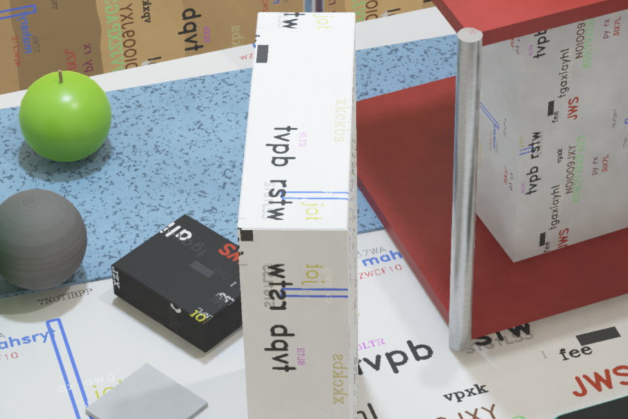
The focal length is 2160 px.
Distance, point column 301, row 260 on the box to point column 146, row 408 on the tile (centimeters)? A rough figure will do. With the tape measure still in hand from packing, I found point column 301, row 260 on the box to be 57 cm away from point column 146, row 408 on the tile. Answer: 57 cm
